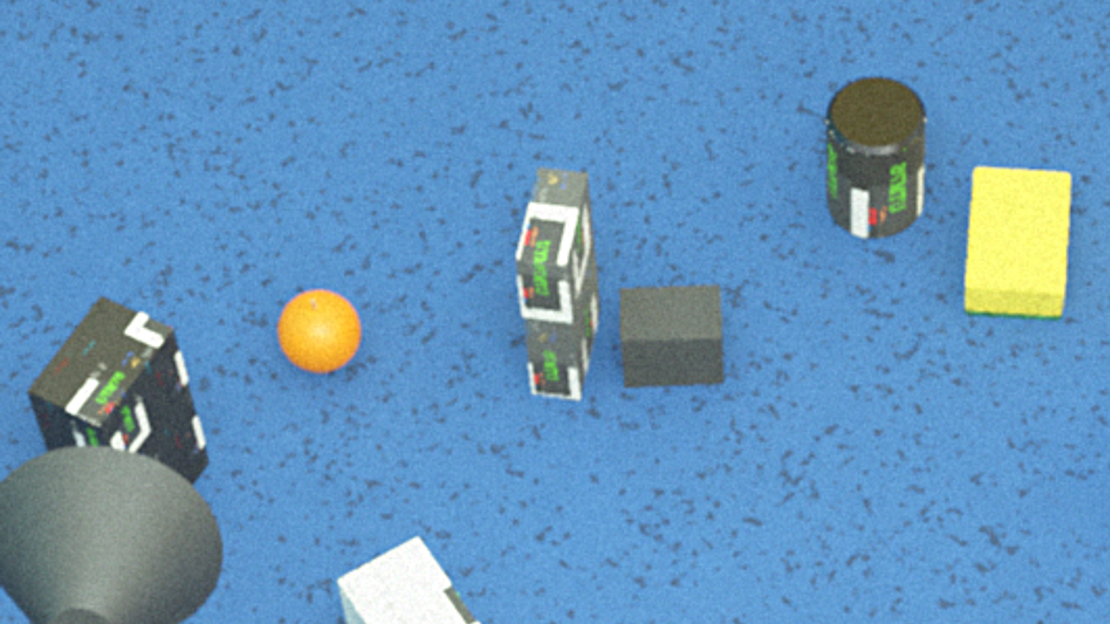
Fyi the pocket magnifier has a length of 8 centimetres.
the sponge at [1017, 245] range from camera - 270 centimetres
